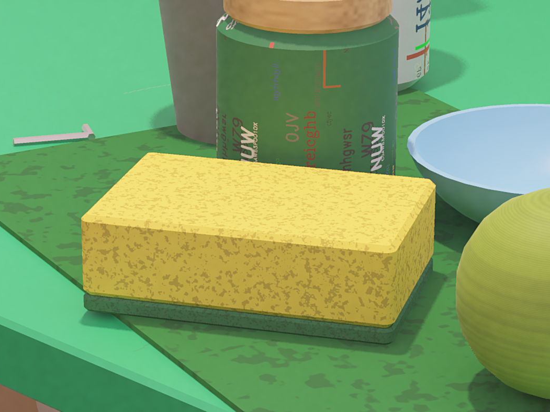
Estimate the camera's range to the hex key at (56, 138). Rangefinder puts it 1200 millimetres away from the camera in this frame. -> 1200 millimetres
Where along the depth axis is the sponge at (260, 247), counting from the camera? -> 939 millimetres
